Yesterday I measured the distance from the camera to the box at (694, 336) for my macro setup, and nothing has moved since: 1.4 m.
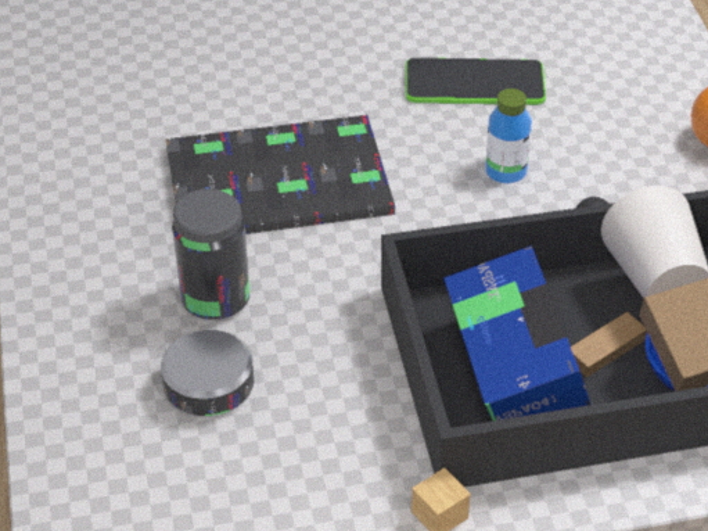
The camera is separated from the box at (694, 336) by 1.4 m.
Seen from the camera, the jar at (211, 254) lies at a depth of 1.46 m.
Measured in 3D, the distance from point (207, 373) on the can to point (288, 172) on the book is 0.31 m.
